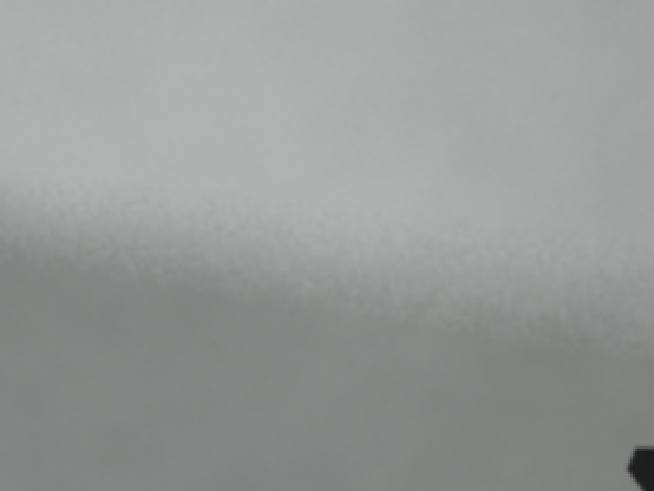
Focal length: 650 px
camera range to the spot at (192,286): 14.2 cm
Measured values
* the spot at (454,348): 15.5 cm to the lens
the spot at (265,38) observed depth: 12 cm
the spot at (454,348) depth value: 15.5 cm
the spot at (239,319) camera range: 14.3 cm
